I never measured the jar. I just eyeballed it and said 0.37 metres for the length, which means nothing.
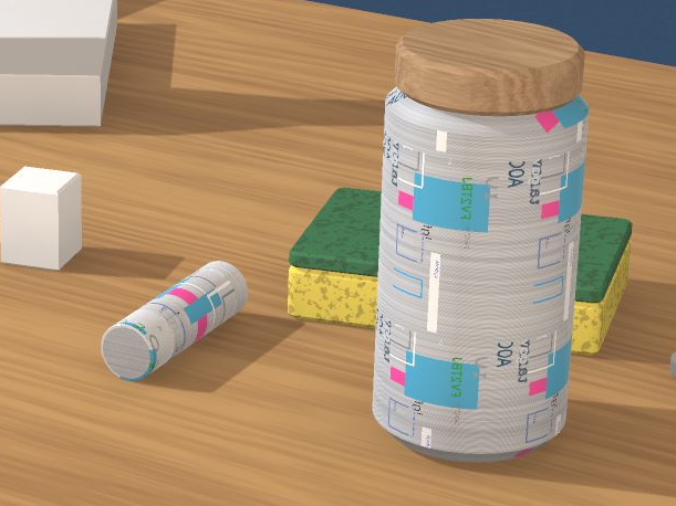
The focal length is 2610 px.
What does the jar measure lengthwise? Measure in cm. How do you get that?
Distance from the camera ≈ 83.9 cm
Opposite edges: (470, 462), (491, 19)
Size in pixels = √((491 − 470)² + (462 − 19)²) = 443 px
Real size = distance from the camera × size in pixels / focal length = 83.9 × 443 / 2610 = 14.2 cm
